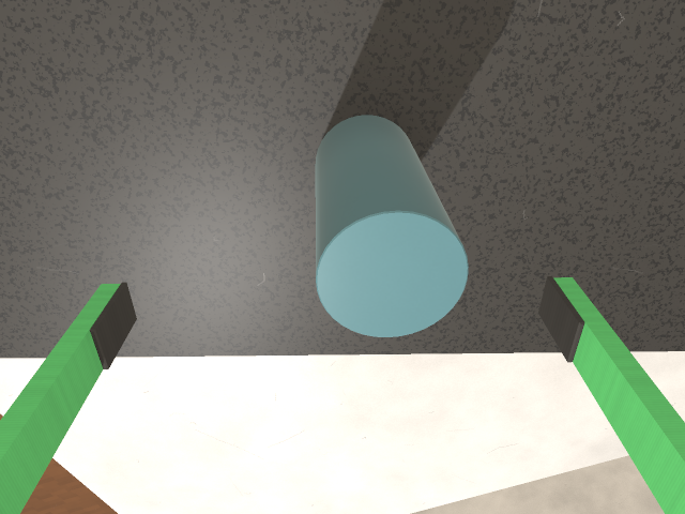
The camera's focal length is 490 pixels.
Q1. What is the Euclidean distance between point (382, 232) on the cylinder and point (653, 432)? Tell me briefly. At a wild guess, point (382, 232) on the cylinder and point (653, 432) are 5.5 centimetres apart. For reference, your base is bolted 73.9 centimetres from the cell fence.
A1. Around 7.2 centimetres.

